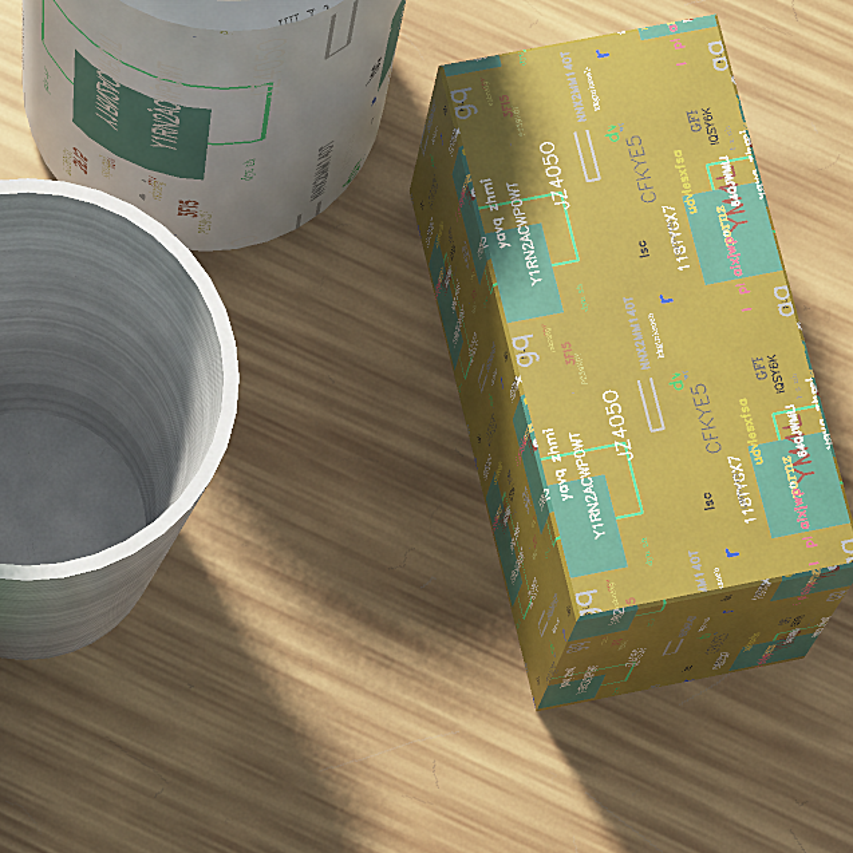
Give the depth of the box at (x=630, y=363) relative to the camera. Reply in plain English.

Around 920 mm.

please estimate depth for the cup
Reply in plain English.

The cup sits about 980 mm away.

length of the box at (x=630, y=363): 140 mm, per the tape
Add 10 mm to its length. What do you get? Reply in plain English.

That comes to 150 mm.

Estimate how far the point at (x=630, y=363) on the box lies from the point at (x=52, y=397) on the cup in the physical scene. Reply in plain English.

133 mm

